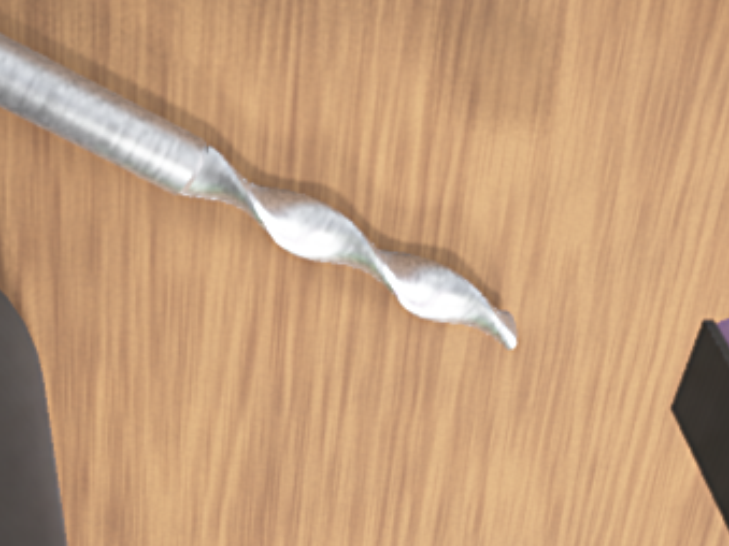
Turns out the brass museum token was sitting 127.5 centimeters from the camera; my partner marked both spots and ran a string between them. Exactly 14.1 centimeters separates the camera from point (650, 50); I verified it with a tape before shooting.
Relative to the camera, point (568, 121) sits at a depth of 14.3 centimeters.
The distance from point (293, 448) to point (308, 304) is 2.5 centimeters.
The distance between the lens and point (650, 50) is 14.1 centimeters.
